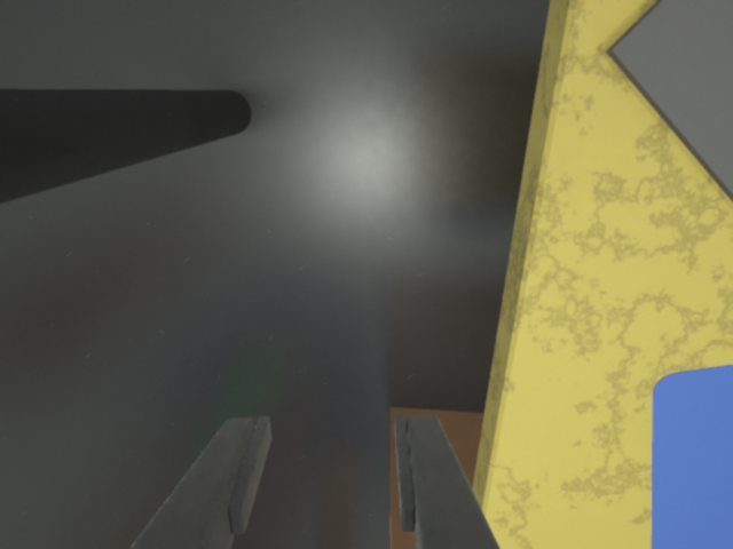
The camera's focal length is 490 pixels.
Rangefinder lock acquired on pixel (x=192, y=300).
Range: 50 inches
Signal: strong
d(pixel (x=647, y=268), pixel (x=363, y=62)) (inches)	37
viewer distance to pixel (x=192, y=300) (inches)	50
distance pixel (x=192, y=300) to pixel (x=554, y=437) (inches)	45
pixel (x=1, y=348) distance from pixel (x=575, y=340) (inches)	62
